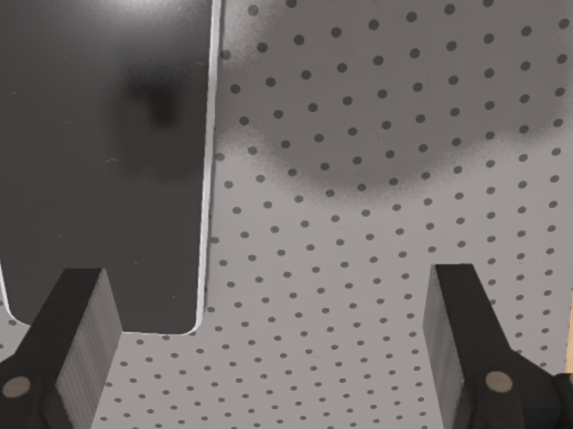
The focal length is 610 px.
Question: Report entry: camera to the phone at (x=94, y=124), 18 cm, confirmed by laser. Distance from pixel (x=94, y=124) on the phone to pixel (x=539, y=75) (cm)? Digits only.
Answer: 13

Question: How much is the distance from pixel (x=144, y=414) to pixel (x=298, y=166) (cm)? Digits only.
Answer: 14

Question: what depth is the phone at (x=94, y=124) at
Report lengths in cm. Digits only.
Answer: 18

